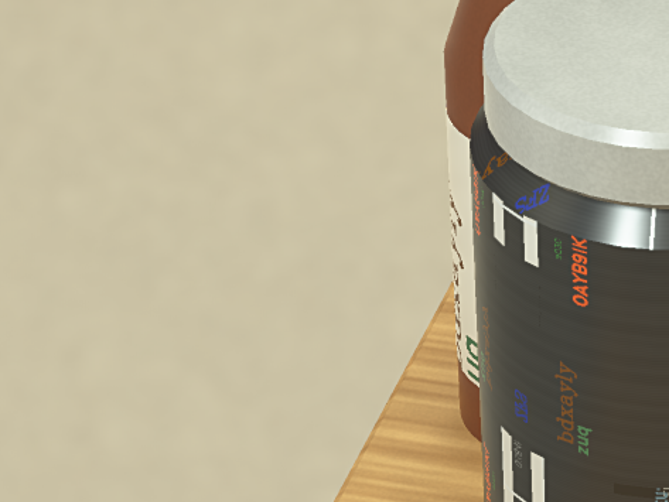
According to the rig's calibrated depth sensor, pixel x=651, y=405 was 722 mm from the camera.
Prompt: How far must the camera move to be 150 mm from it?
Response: It works out to 572 mm.

